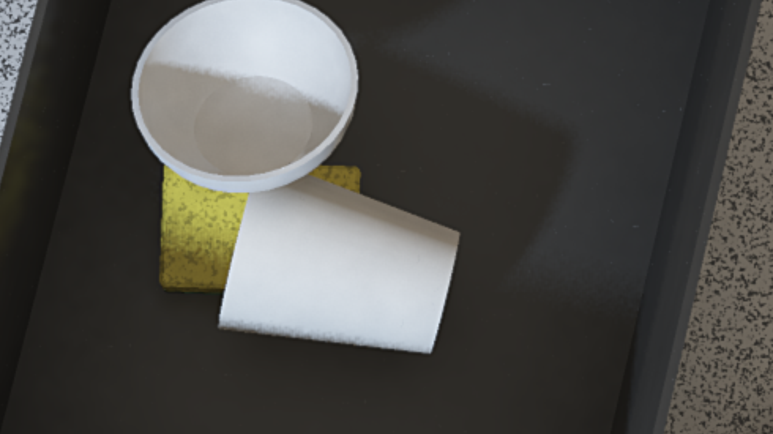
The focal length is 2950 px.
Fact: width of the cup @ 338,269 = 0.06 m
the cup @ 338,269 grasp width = 0.06 m
